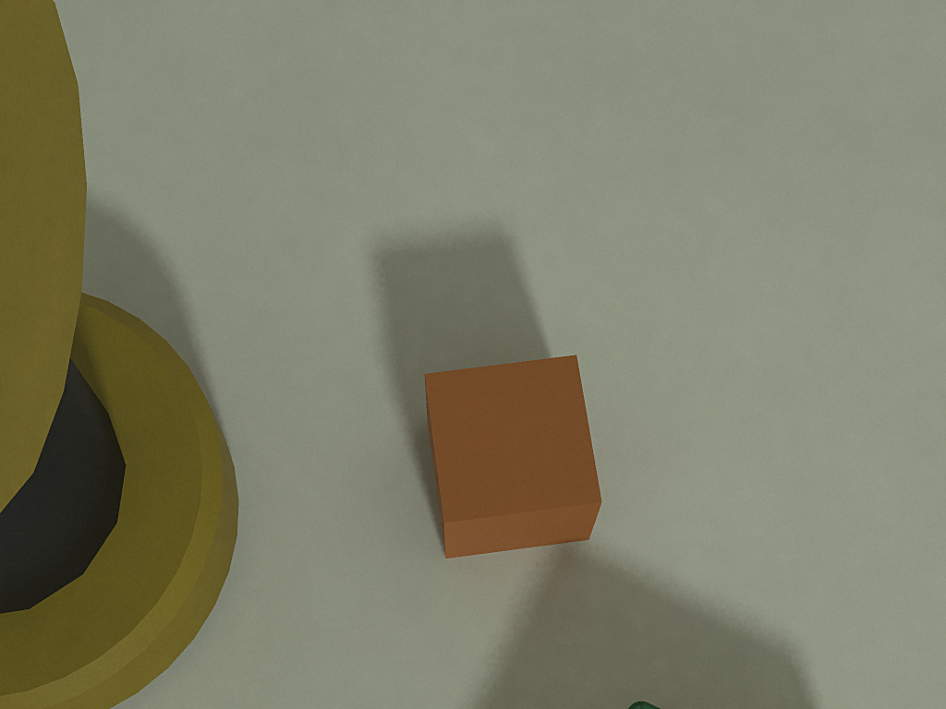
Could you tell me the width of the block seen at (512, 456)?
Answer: 3.7 cm.
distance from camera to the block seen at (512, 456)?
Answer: 34.1 cm.
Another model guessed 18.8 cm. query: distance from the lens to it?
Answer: 34.1 cm.
